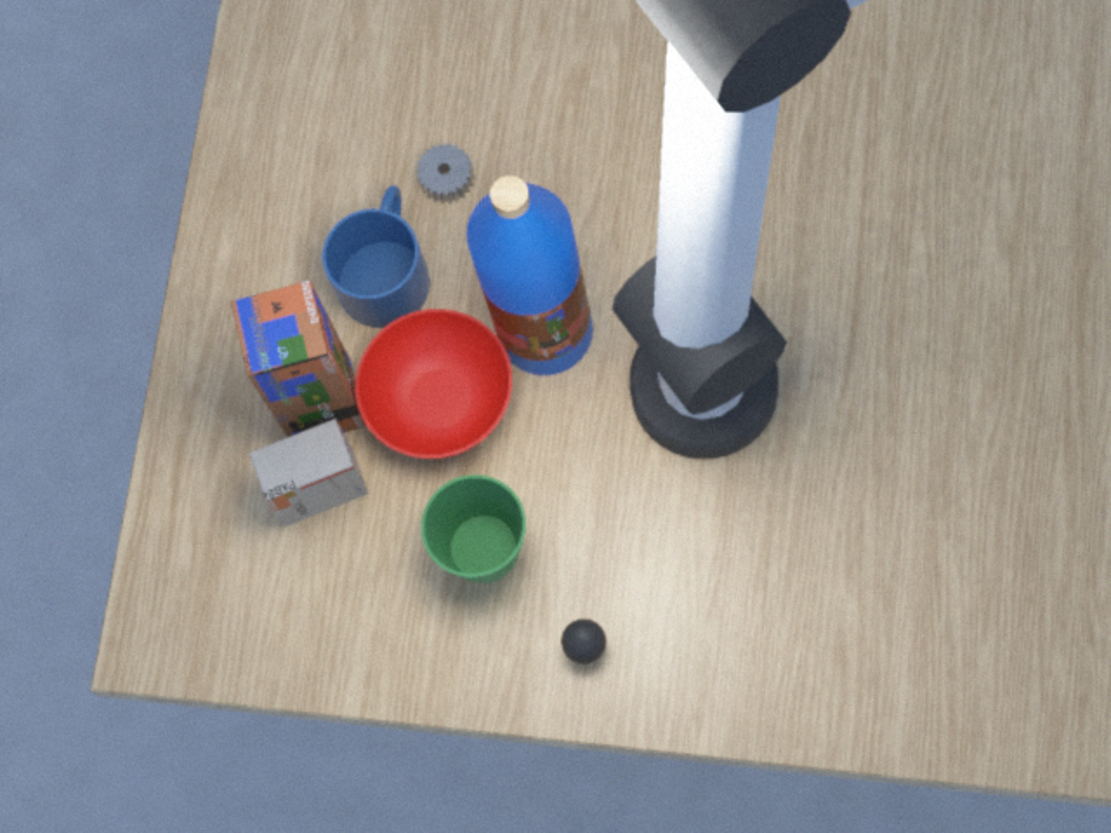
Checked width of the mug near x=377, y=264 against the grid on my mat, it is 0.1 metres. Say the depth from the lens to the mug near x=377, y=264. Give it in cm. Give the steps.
Actual size ≈ 10.0 cm (given)
Edge pixels: (329, 277), (419, 245)
Size in pixels = √((419 − 329)² + (277 − 245)²) = 96 px
Focal length ≈ 2310 px
Depth = focal length × actual size / size in pixels = 2310 × 10.0 / 96 = 240.6 cm
